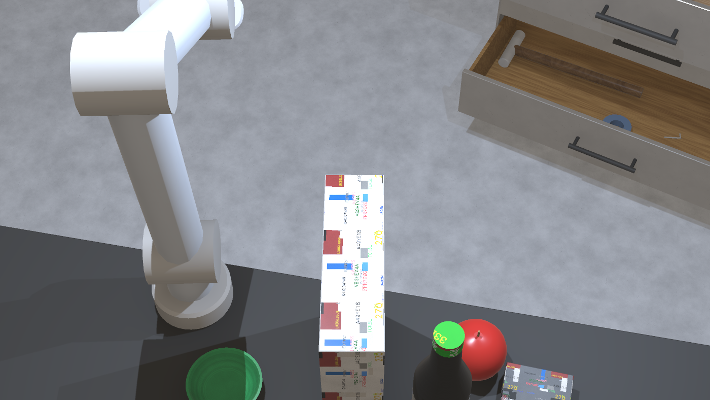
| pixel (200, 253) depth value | 115 cm |
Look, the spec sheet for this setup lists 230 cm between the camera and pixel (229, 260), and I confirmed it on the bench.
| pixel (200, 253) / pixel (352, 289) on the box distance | 26 cm |
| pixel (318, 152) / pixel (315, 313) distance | 127 cm |
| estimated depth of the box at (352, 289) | 94 cm |
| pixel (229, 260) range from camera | 230 cm |
